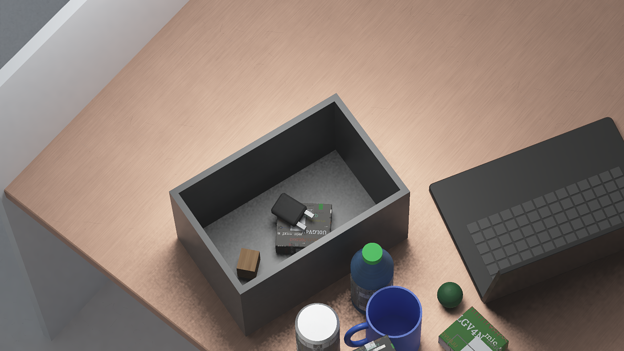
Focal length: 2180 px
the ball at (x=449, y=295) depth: 3.31 meters
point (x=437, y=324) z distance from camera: 3.34 meters
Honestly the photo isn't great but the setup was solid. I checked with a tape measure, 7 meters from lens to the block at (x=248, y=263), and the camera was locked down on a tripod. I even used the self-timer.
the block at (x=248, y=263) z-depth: 7 meters
